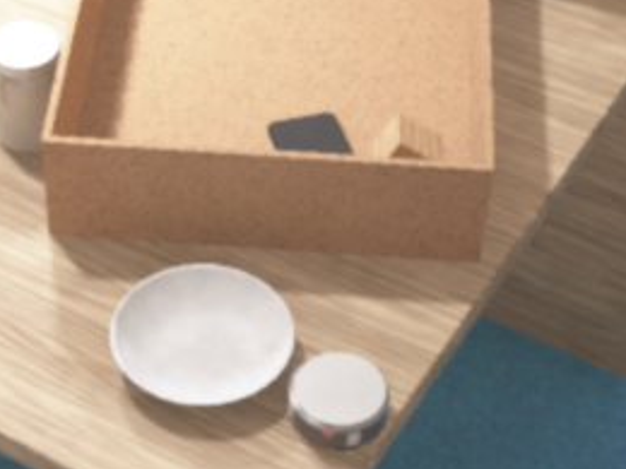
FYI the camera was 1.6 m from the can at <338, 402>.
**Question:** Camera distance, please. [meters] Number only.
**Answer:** 1.6

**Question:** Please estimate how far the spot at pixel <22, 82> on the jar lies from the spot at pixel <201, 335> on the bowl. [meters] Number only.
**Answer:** 0.31

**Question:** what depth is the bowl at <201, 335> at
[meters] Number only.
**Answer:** 1.69

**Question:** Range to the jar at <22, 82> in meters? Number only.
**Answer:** 1.78

